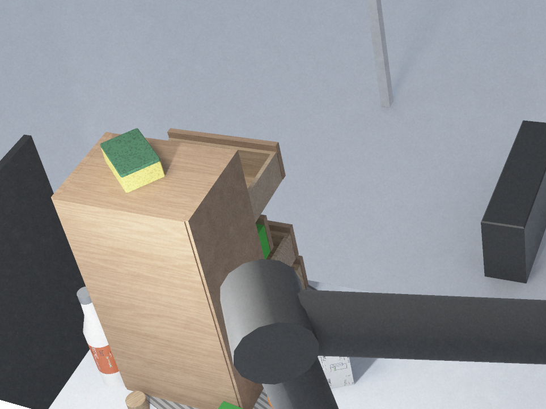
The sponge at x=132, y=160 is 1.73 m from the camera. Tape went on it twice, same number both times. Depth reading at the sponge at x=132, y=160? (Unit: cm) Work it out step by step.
Depth ≈ 173.0 cm (from the question)
So the depth is 173.0 cm.
